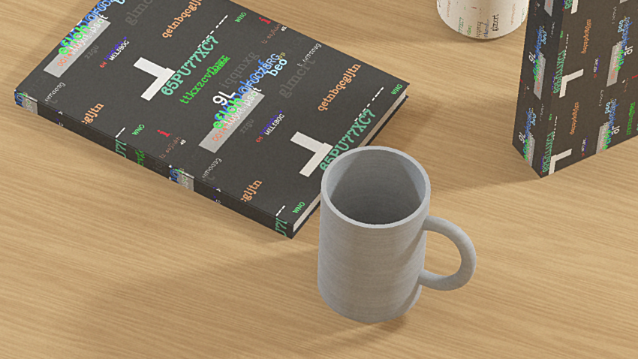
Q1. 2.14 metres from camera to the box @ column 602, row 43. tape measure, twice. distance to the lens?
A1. That's 2.14 metres.

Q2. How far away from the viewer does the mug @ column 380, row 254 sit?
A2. 2.06 metres from the camera.

